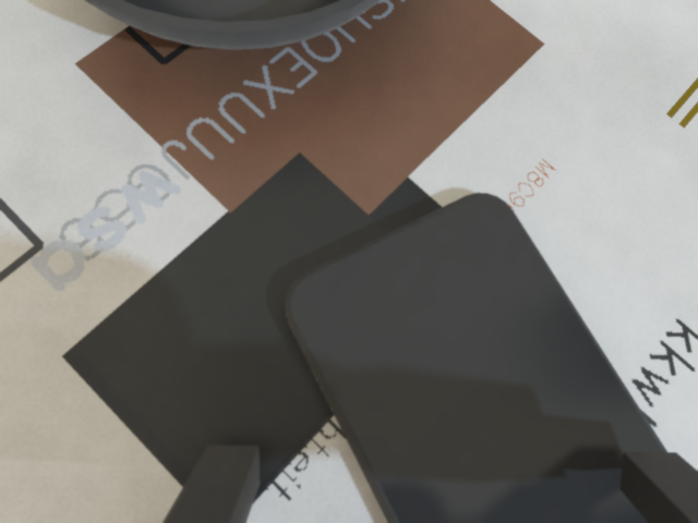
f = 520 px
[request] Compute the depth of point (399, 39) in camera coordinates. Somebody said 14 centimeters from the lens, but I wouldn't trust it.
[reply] About 16.4 centimeters.
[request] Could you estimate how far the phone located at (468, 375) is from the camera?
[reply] About 12.7 centimeters.
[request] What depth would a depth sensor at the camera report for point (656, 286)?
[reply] About 14.8 centimeters.
